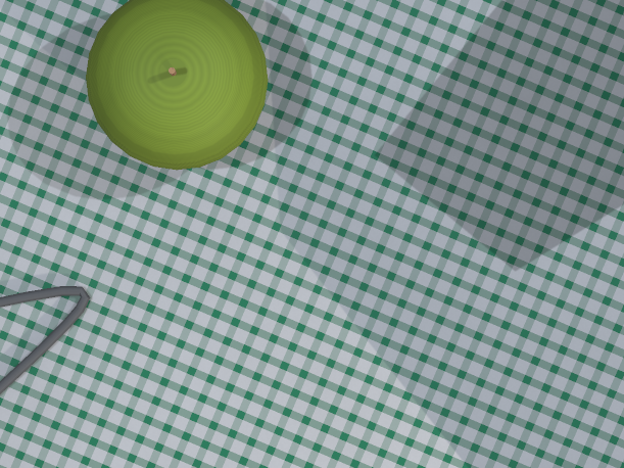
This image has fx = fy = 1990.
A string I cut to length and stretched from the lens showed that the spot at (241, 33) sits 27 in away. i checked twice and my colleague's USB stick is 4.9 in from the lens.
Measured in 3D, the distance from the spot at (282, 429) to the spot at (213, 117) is 5 in.
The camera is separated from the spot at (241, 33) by 27 in.
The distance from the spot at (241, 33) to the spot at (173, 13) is 1 in.
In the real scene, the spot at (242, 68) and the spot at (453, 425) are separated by 6.2 in, point to point.
